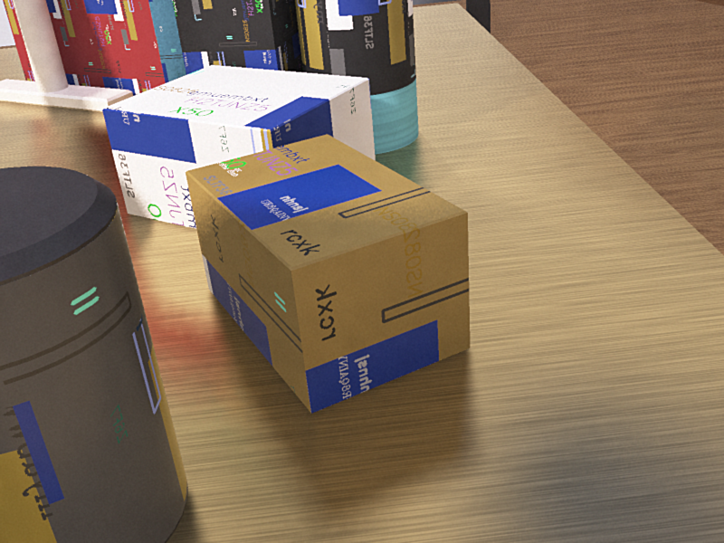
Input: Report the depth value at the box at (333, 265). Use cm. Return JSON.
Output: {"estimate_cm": 27.2}
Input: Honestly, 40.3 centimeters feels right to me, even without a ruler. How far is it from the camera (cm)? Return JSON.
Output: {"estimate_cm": 27.2}
